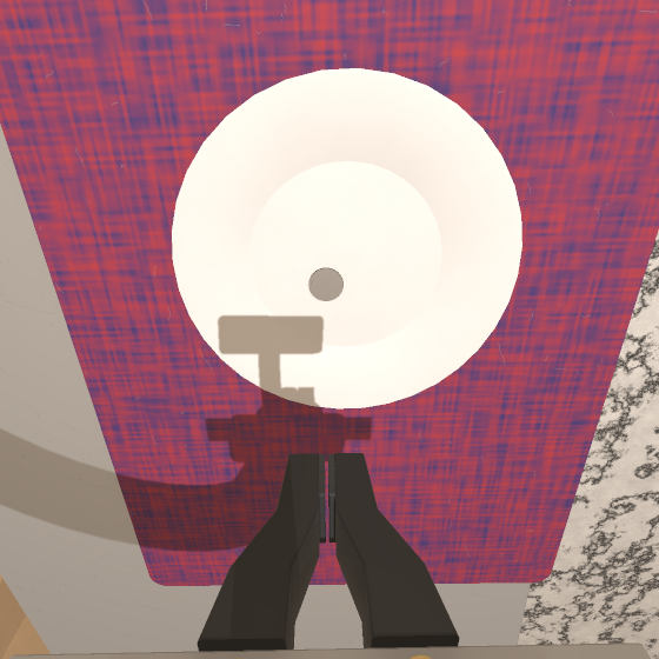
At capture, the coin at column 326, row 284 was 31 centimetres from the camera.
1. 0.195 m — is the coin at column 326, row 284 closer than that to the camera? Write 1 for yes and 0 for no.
0
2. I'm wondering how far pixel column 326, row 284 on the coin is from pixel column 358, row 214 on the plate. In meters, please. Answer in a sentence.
The direct distance between pixel column 358, row 214 on the plate and pixel column 326, row 284 on the coin works out to 0.053 m.
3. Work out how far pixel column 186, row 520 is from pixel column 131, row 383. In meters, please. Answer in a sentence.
The direct distance between pixel column 186, row 520 and pixel column 131, row 383 works out to 0.162 m.
